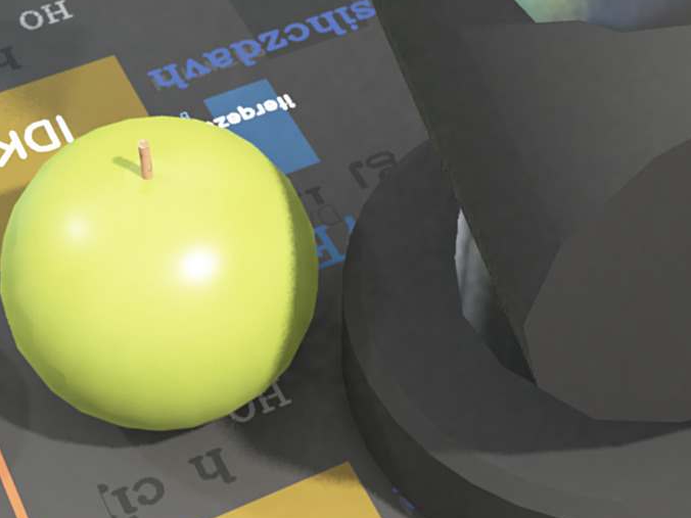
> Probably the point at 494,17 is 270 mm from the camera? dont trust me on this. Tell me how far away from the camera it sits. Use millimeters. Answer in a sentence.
I'd say 274 mm.
